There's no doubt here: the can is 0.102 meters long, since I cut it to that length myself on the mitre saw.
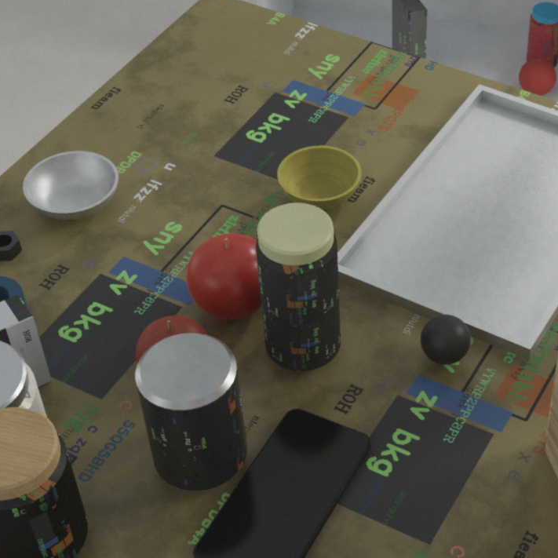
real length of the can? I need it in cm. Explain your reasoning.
Actual size: about 10.2 cm (your figure)
No estimate is needed, so the answer is 10.2 cm.
